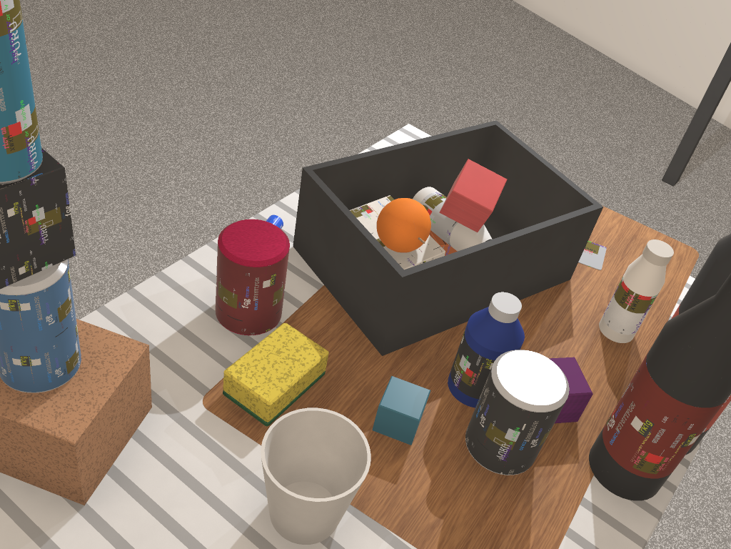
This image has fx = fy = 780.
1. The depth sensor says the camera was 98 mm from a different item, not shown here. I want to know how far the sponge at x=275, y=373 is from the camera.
774 mm
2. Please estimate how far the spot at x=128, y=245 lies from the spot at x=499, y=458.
1742 mm
